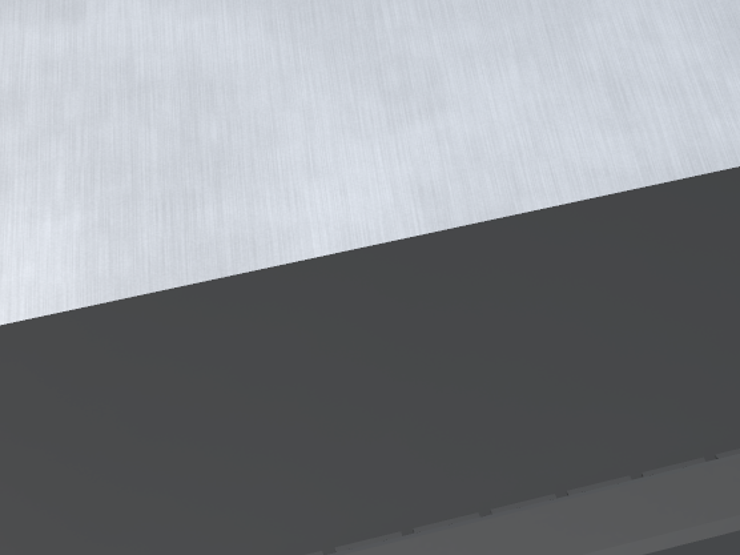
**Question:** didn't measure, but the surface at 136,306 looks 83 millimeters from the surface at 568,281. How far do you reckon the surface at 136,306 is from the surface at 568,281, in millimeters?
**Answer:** 114

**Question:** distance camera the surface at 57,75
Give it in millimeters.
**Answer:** 569

